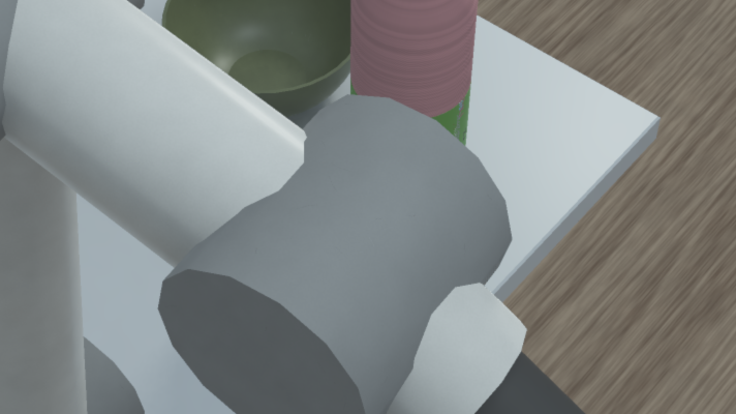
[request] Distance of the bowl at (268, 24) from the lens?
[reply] 58 inches
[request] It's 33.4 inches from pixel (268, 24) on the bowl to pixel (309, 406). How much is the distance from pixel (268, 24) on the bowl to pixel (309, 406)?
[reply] 33.4 inches
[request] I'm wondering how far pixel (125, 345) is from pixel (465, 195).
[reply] 25.7 inches
